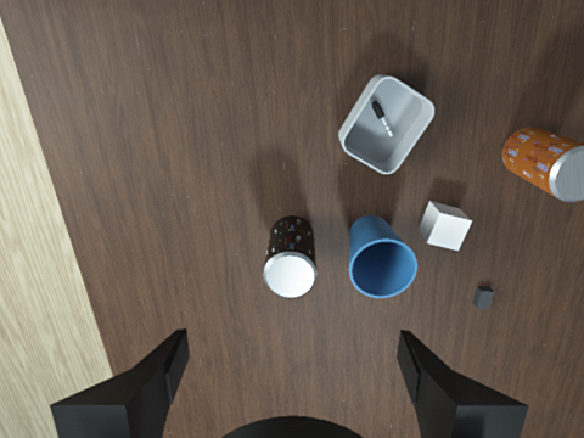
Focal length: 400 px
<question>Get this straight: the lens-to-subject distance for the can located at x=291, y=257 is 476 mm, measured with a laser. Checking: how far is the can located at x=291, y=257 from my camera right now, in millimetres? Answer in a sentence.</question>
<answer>The depth is 476 mm.</answer>
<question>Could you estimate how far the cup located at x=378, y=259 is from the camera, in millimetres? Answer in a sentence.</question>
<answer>It's 578 mm away.</answer>
